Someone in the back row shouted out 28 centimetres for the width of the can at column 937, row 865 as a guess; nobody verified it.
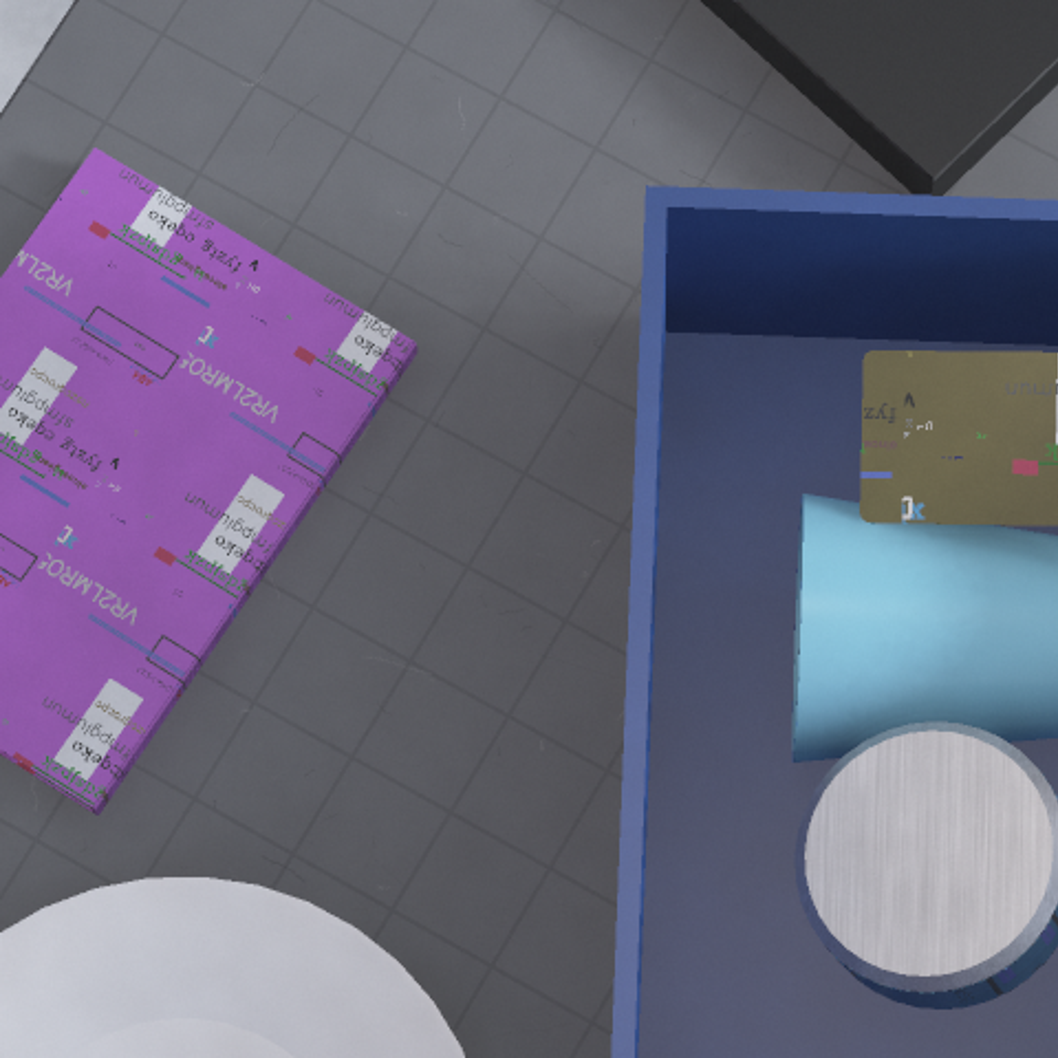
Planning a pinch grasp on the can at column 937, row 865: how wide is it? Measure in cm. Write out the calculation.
Depth ≈ 148.7 cm
Edges: (837, 763), (1041, 967)
Size in the image = √((1041 − 837)² + (967 − 763)²) = 288 px
Focal length ≈ 4830 px
Real size = depth × size in the image / focal length = 148.7 × 288 / 4830 = 8.9 cm
